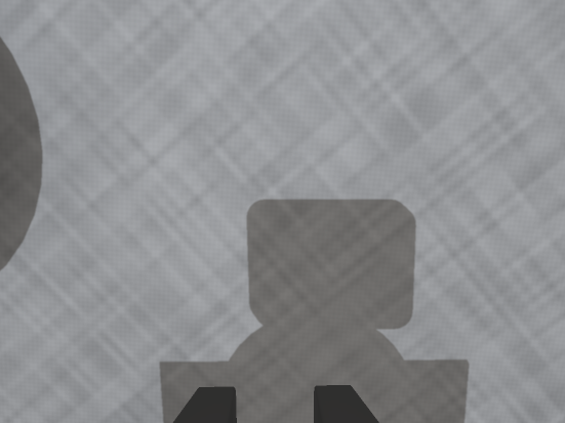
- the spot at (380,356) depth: 15.6 cm
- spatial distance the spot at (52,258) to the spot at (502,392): 15.5 cm
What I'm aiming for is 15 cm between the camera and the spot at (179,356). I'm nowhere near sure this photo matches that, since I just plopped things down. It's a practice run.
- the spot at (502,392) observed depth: 15.9 cm
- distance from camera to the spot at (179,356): 15.7 cm
